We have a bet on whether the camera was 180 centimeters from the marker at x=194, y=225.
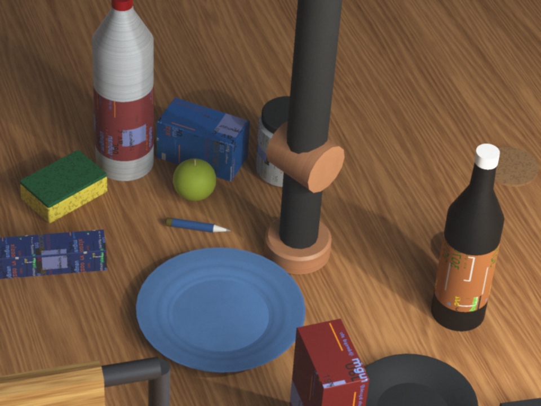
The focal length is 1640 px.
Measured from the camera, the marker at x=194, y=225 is 239 centimeters away.
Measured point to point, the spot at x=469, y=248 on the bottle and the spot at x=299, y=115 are 29 centimeters apart.
